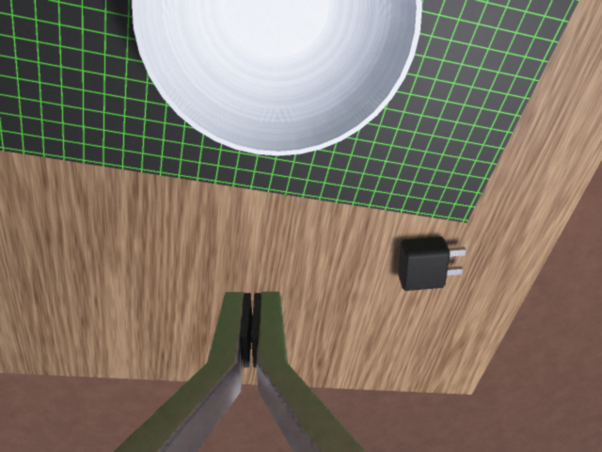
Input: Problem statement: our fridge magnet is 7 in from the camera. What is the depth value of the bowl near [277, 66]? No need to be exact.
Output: 14 in.
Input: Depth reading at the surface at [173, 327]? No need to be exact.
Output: 20 in.
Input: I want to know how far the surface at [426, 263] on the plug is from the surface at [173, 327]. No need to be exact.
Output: 10 in.
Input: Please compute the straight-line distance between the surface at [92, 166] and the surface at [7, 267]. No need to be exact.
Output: 5 in.
